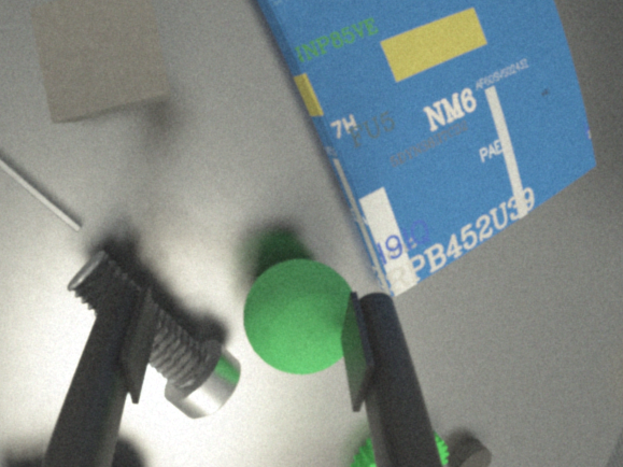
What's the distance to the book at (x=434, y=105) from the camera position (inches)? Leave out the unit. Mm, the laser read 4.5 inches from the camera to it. 4.5
